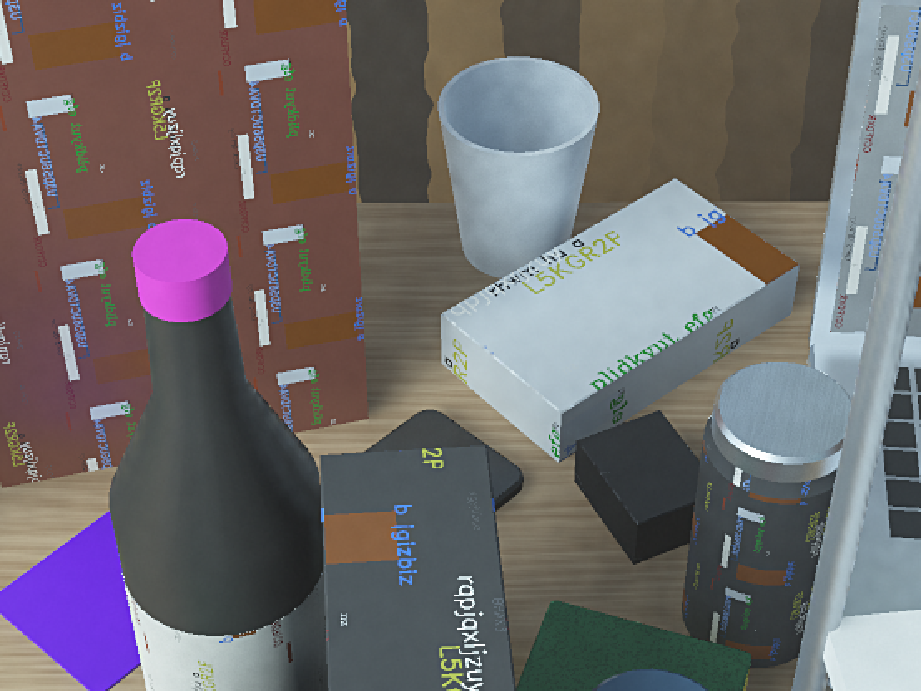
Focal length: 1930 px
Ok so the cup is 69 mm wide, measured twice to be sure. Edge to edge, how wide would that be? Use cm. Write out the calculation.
Physical span: about 6.9 cm (given)
There's nothing to calculate: the width is 6.9 cm.
